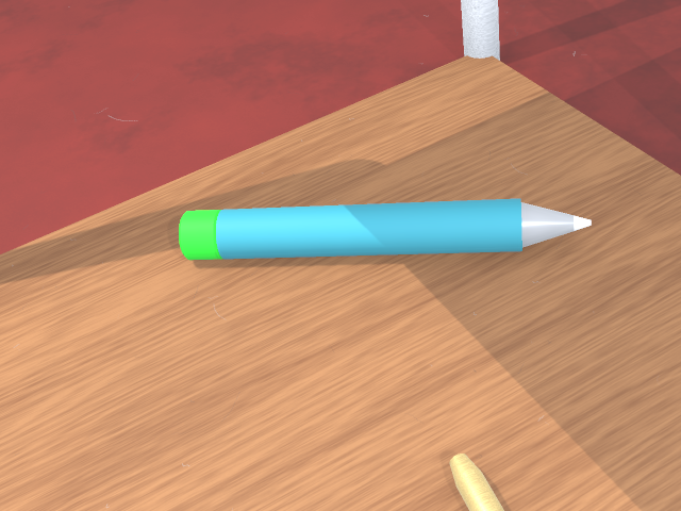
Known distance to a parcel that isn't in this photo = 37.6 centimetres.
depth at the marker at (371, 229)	29.8 centimetres
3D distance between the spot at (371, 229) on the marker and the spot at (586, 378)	8.6 centimetres
